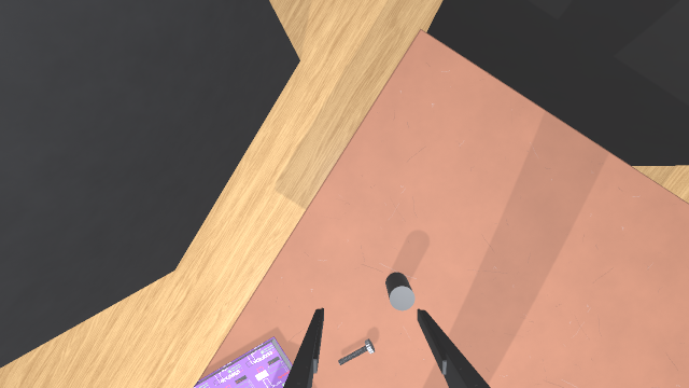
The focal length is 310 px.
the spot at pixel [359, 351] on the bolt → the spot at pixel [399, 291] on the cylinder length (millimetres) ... 124
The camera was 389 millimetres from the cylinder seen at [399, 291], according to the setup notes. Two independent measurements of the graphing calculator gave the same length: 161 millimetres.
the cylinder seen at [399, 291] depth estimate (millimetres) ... 389
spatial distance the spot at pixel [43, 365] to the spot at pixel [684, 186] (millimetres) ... 2495
